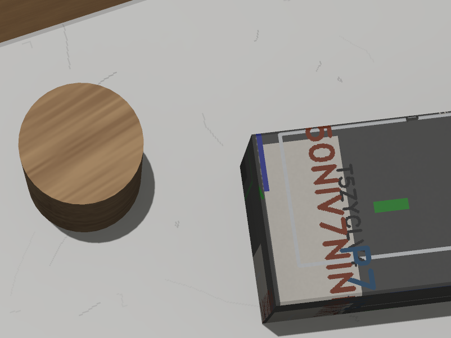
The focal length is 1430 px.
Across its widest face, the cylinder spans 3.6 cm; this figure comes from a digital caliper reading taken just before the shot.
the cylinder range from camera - 42.1 cm.
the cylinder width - 3.6 cm.
